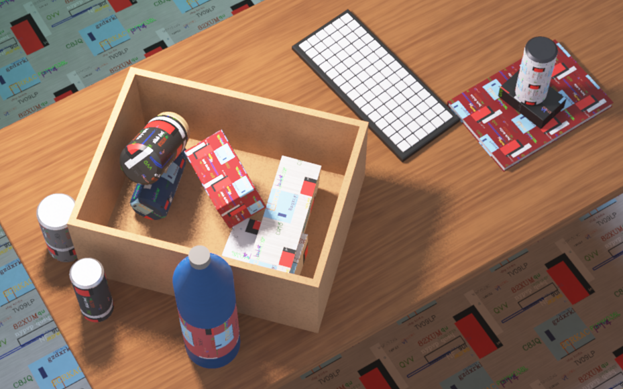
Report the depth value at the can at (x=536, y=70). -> 7.6 ft.
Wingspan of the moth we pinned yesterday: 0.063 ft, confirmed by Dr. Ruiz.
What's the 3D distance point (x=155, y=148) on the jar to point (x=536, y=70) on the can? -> 2.1 ft.
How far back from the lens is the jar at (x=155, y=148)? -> 7.2 ft.
